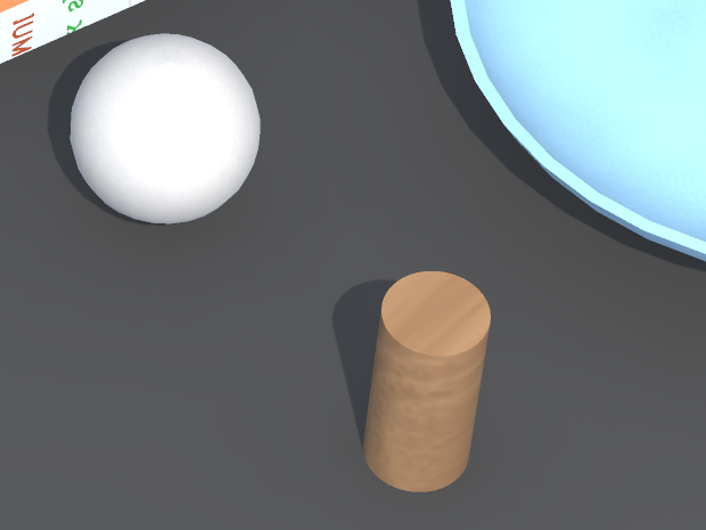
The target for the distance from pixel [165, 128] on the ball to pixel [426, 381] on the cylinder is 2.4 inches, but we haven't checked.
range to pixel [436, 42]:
51.2 inches
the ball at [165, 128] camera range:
48.5 inches
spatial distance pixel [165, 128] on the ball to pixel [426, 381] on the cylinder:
3.3 inches
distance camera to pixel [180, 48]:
48.8 inches
